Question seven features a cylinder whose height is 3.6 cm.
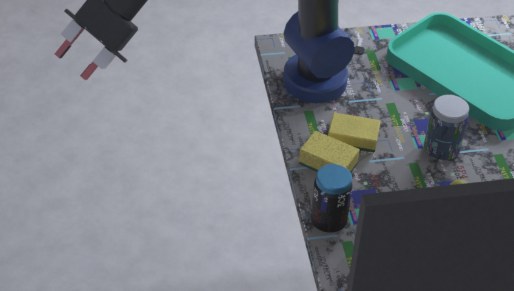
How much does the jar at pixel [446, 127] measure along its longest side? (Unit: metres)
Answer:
0.12 m.
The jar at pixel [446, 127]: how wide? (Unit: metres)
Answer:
0.07 m.
